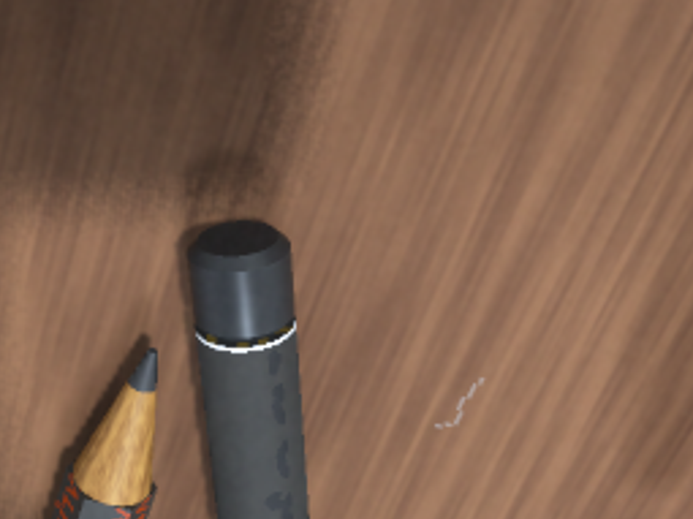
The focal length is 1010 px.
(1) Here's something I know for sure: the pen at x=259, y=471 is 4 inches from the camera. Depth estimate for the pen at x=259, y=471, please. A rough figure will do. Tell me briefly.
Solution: Along the camera's viewing axis, the pen at x=259, y=471 is 4 inches out.
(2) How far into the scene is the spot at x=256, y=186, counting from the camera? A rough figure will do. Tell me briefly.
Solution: The camera is separated from the spot at x=256, y=186 by 4 inches.
